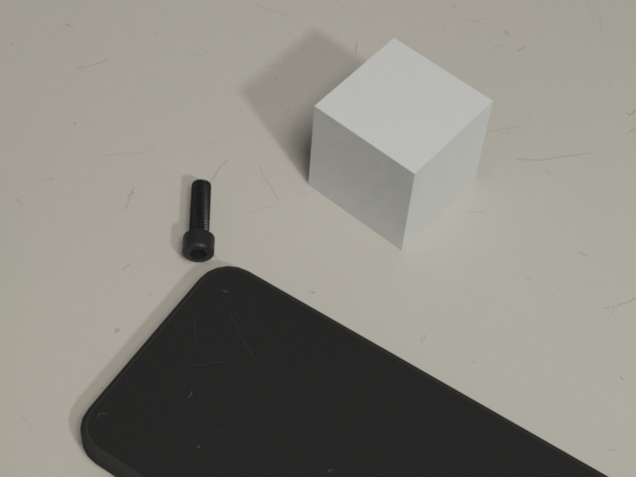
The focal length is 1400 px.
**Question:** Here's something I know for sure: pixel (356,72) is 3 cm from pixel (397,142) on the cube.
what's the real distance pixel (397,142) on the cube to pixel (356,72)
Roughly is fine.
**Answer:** 3 cm

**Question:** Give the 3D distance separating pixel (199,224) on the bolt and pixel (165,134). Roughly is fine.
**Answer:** 5 cm

